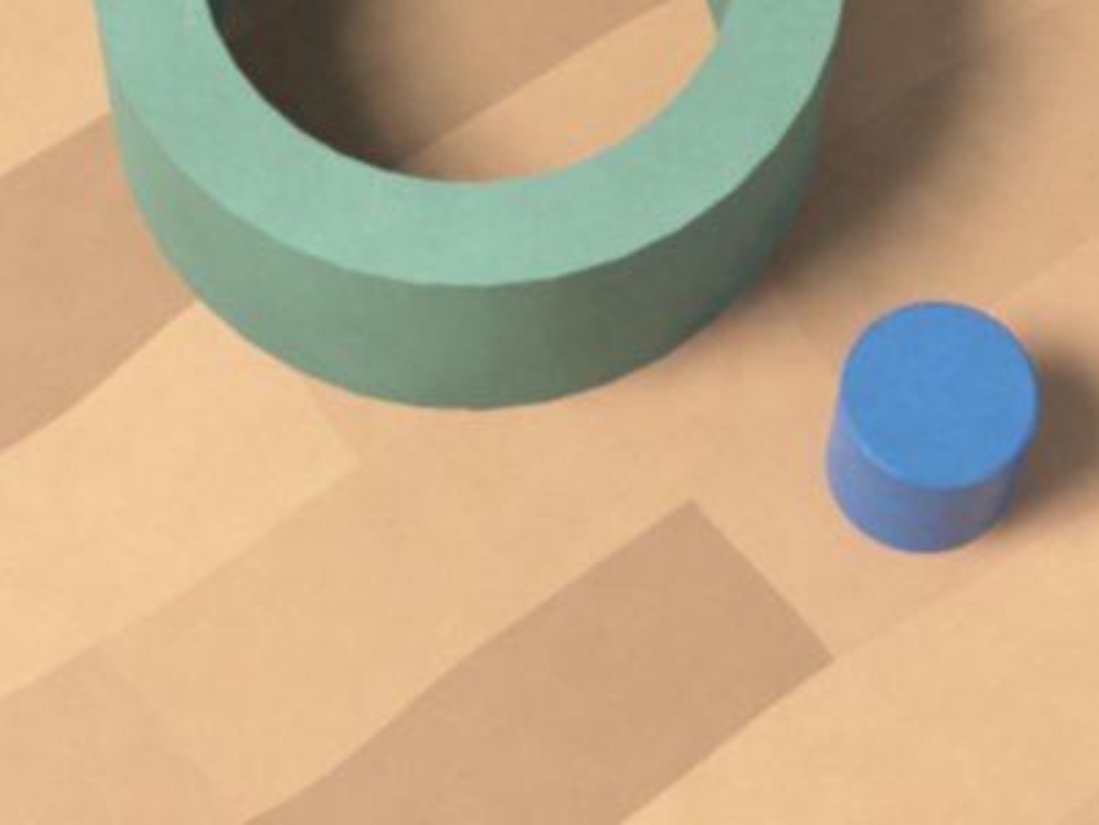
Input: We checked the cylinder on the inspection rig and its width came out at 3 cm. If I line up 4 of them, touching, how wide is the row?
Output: 12 cm
